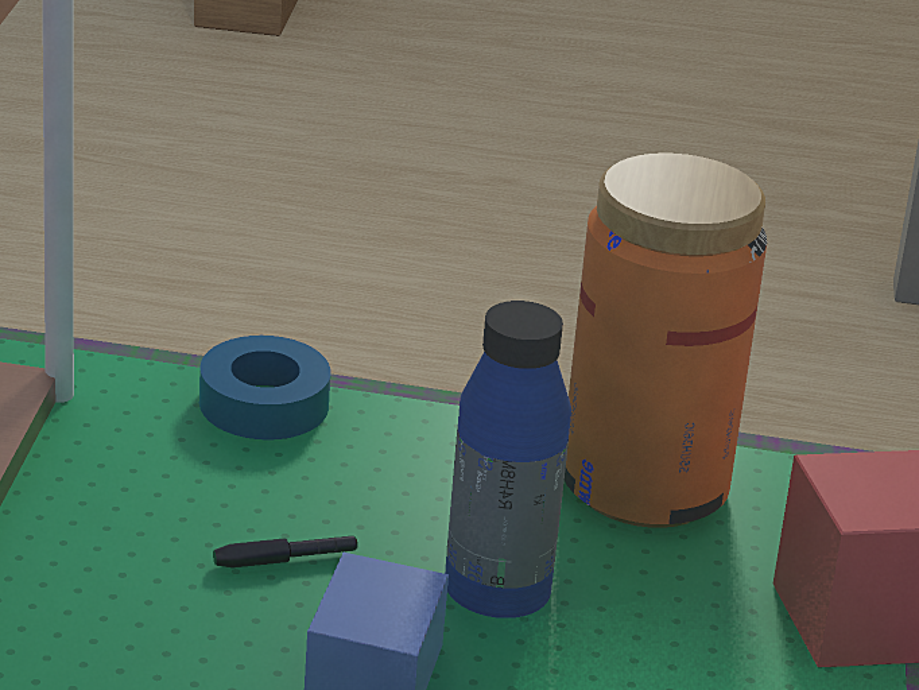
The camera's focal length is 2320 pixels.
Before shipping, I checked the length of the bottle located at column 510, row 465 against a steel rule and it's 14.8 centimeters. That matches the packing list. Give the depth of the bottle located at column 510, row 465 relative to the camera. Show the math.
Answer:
Physical size ≈ 14.8 cm, as given
Edges: (495, 616), (525, 300)
Apparent size = sqrt((525 - 495)^2 + (616 - 300)^2) = 317 px
Depth = focal length * physical size / apparent size = 2320 * 14.8 / 317 = 108.3 cm
